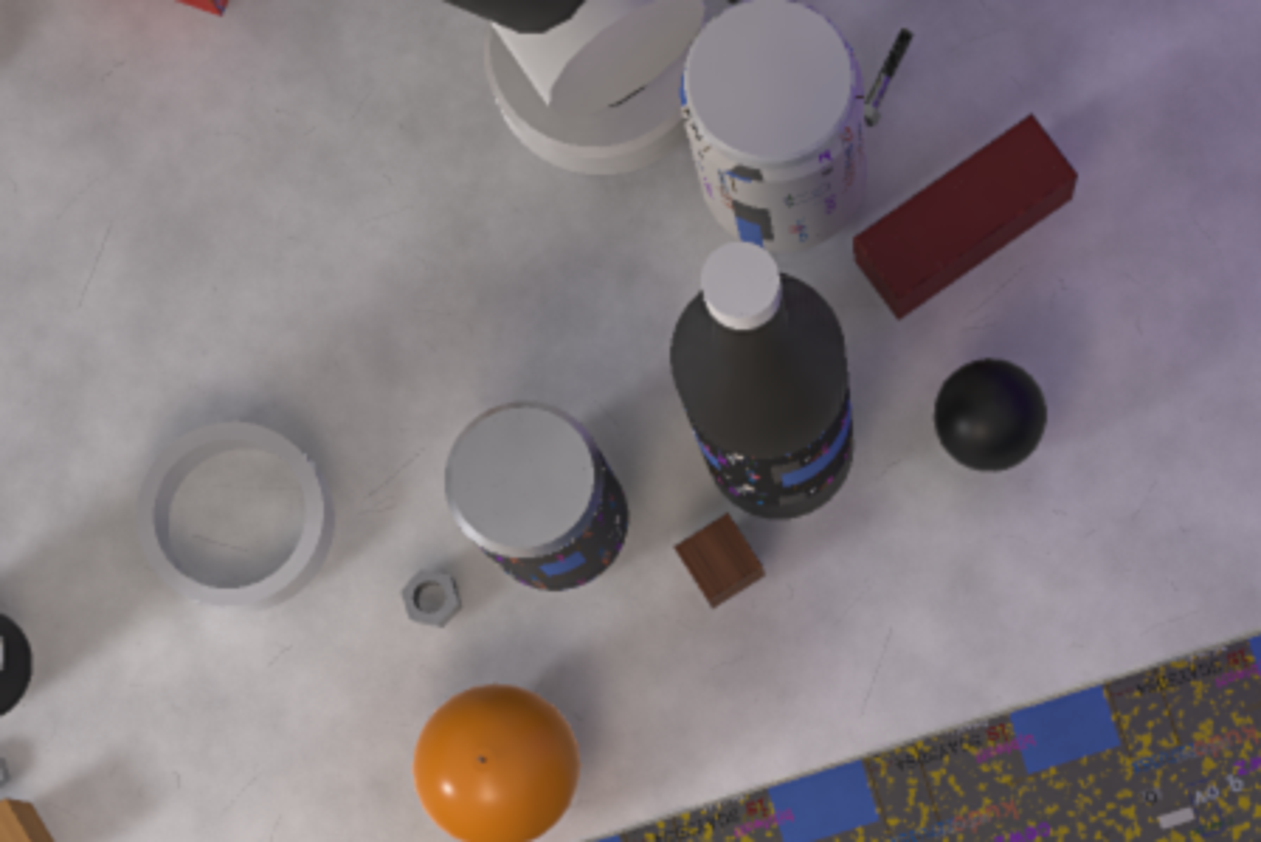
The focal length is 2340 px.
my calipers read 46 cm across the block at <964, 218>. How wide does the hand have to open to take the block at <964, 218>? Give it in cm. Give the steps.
46 cm can't be right, so I'll go by the picture.
Depth: about 116.7 cm
Edge pixels: (938, 177), (991, 254)
Apparent span = sqrt((991 - 938)^2 + (254 - 177)^2) = 93 px
Physical span = depth * apparent span / focal length = 116.7 * 93 / 2340 = 4.6 cm
